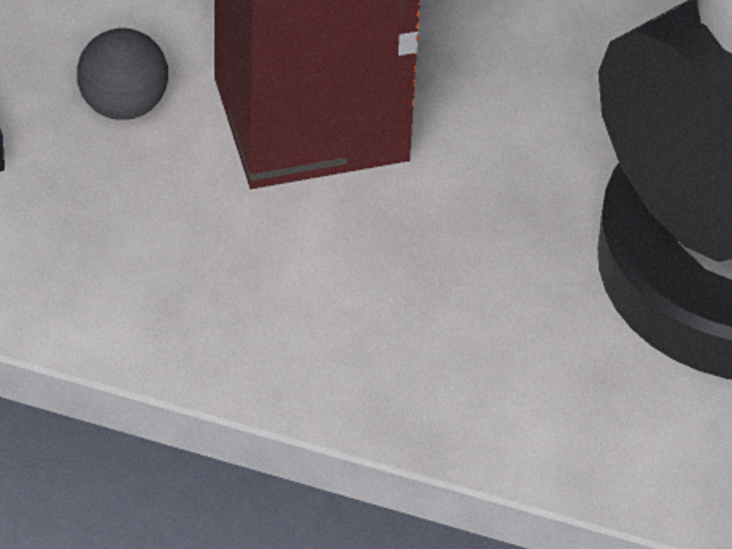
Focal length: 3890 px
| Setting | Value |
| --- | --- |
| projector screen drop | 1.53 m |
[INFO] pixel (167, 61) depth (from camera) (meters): 1.84
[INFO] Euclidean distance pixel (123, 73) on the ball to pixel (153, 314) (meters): 0.12
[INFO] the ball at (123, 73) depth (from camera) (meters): 1.79
